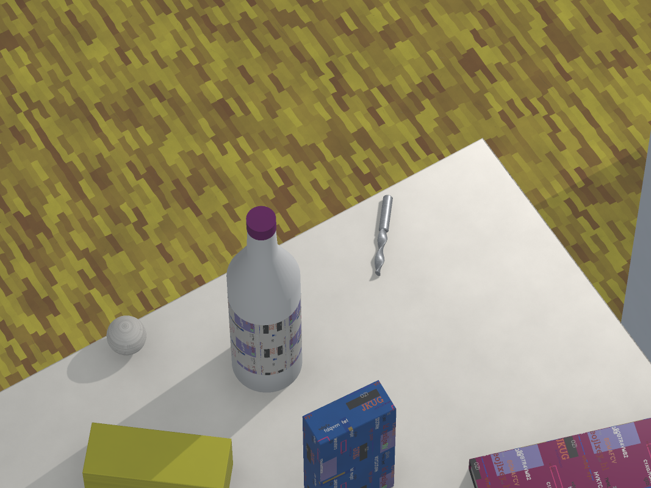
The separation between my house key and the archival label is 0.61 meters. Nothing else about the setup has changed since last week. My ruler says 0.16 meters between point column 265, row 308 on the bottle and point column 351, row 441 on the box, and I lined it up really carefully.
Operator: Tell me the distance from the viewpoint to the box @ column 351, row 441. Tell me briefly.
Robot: Depth: 3.17 meters.
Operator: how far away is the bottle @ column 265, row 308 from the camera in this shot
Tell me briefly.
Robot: The camera is 3.21 meters from the bottle @ column 265, row 308.
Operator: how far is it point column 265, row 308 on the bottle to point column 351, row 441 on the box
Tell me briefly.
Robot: 0.16 meters, as you mentioned.
